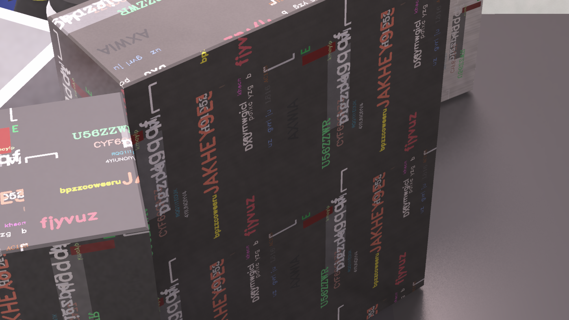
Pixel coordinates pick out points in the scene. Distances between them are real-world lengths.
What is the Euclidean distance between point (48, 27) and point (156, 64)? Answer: 187 millimeters
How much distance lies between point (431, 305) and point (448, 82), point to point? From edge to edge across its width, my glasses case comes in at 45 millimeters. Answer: 170 millimeters
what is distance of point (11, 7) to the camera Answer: 704 millimeters
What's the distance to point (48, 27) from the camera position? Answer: 586 millimeters
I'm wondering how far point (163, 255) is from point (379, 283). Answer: 151 millimeters
